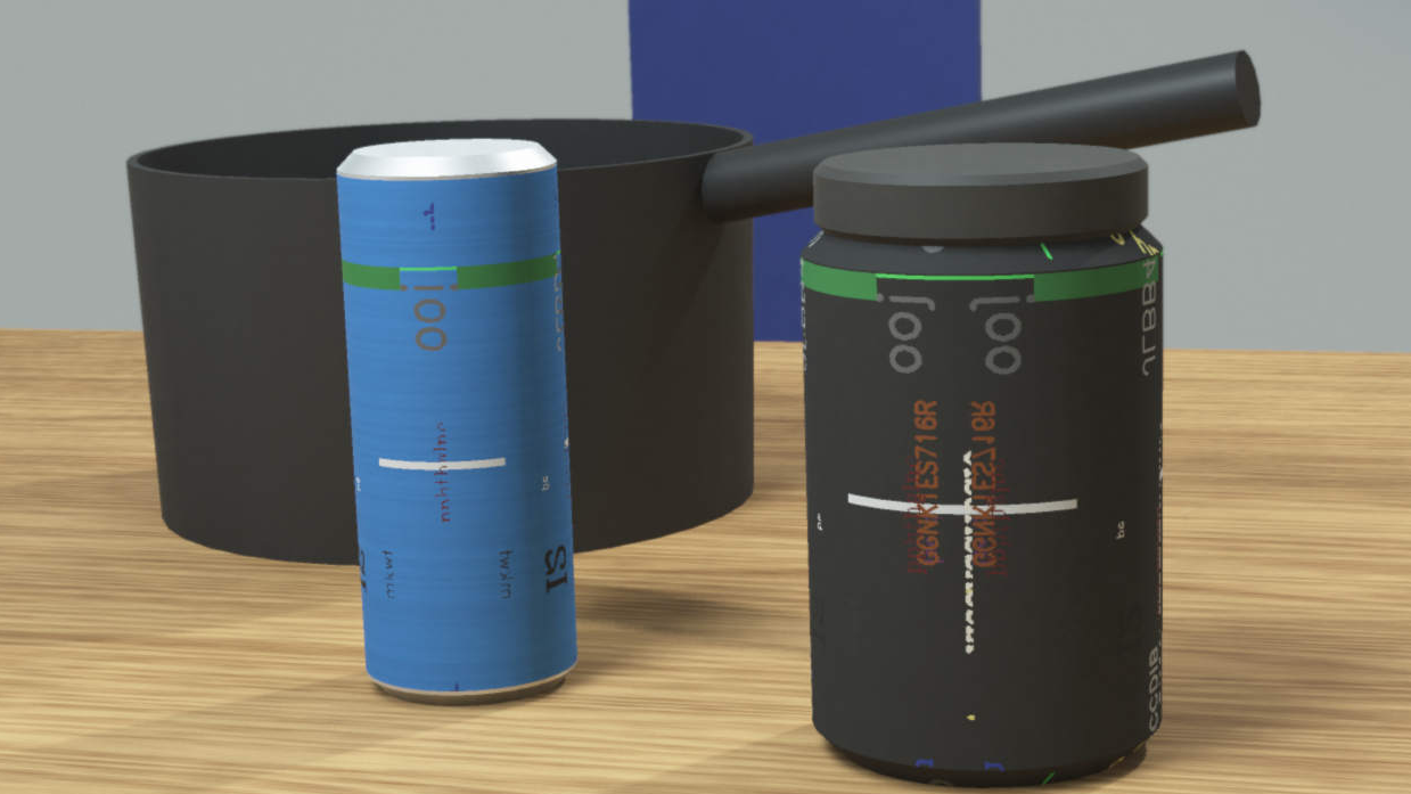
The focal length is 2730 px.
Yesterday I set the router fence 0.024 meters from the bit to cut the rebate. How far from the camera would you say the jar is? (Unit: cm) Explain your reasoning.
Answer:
Physical size ≈ 14.3 cm
Endpoints: (982, 144), (982, 787)
Size in pixels = 787 − 144 = 643 px
Depth = focal length × physical size / size in pixels = 2730 × 14.3 / 643 = 60.7 cm
